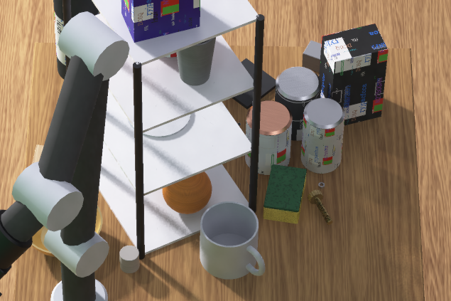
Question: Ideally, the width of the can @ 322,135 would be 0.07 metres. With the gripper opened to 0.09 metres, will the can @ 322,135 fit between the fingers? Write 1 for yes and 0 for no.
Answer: 1

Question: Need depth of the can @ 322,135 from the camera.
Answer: ~3.75 metres

